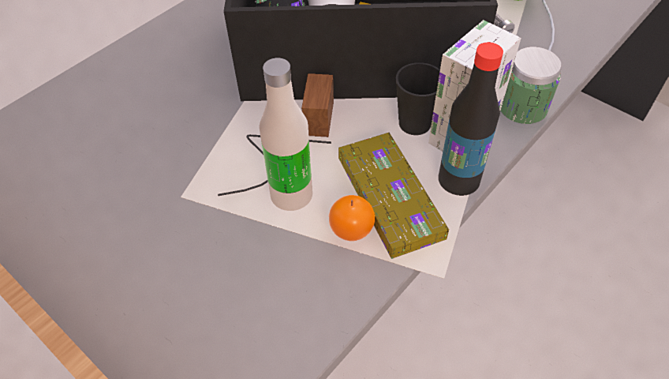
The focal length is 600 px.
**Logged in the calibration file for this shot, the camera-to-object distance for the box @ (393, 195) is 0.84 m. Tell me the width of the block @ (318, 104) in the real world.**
~0.045 m

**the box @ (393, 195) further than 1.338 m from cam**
no

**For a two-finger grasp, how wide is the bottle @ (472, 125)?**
~0.06 m

